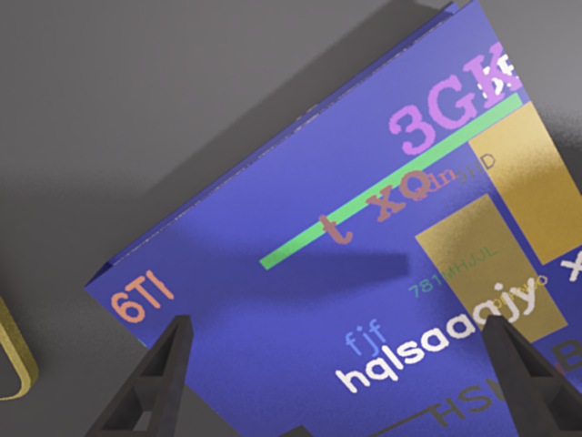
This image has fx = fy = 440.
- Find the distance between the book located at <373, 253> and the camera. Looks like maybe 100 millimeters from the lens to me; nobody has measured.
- The depth is 117 millimeters.
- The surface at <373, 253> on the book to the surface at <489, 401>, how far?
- The distance is about 65 millimeters.
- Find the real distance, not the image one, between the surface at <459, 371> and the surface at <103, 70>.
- They're about 133 millimeters apart.
